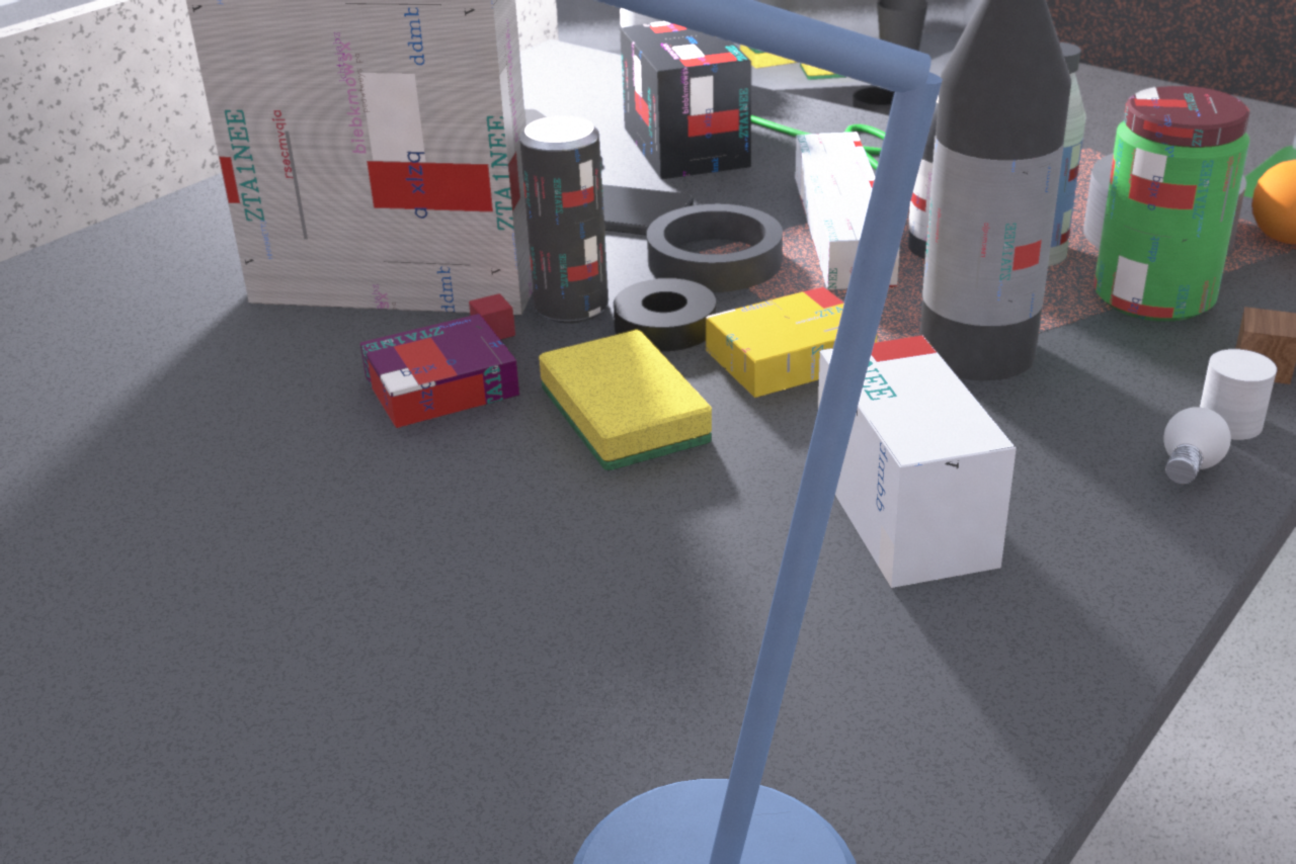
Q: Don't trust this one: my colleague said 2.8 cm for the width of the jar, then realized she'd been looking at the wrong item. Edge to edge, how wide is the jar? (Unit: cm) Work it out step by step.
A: Depth ≈ 94.4 cm
Endpoints: (1108, 193), (1234, 212)
Apparent span = √((1234 - 1108)² + (212 - 193)²) = 127 px
Focal length ≈ 1430 px
Physical span = depth × apparent span / focal length = 94.4 × 127 / 1430 = 8.4 cm
